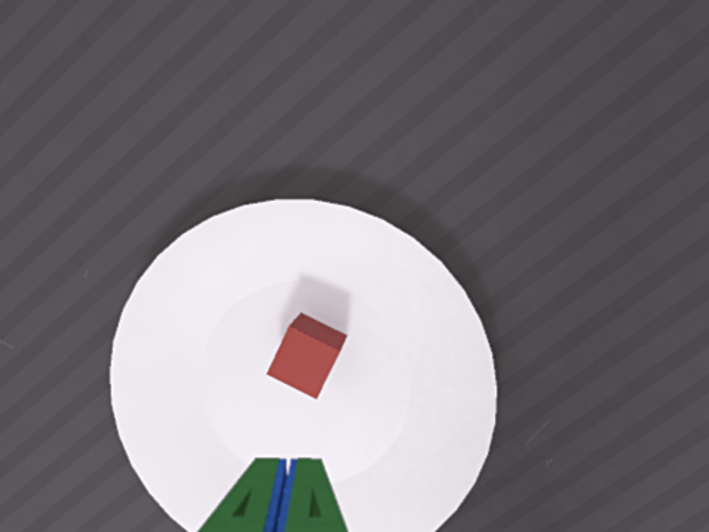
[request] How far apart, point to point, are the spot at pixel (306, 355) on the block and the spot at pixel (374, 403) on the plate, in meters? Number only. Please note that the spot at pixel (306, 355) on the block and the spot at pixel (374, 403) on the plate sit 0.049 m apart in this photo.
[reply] 0.049
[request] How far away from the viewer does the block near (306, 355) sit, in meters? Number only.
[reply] 0.23
